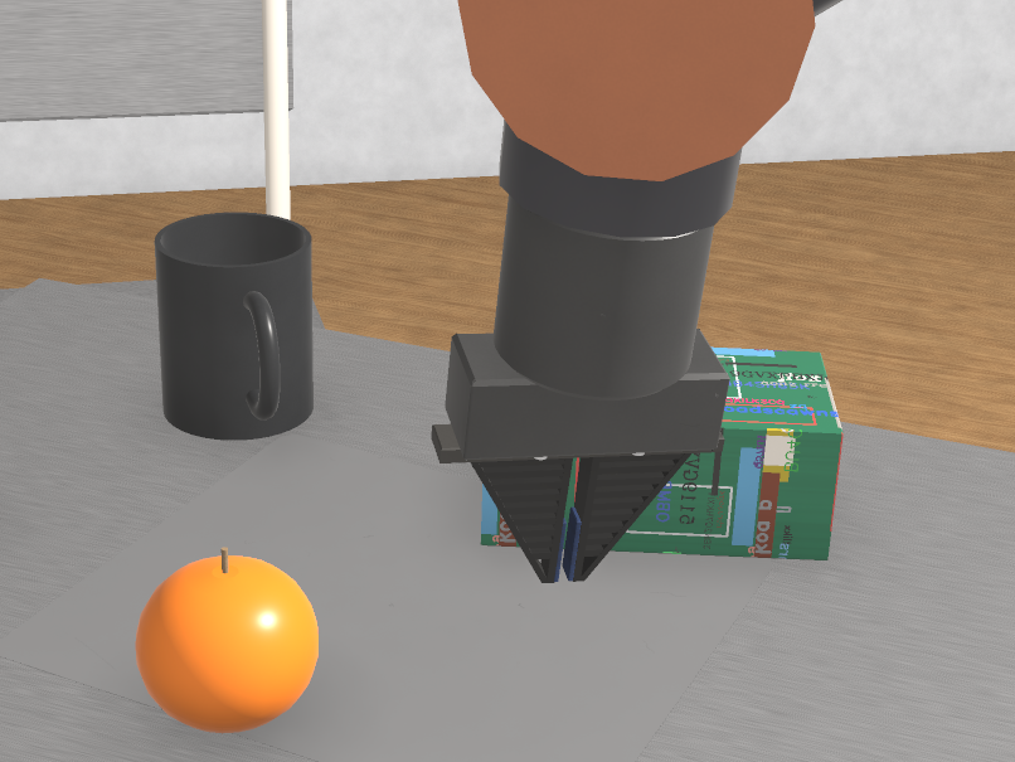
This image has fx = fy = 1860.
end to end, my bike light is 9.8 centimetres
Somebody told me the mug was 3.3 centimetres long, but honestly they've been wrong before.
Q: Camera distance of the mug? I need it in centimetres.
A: 92.1 centimetres.
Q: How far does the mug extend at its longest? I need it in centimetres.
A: 12.2 centimetres.
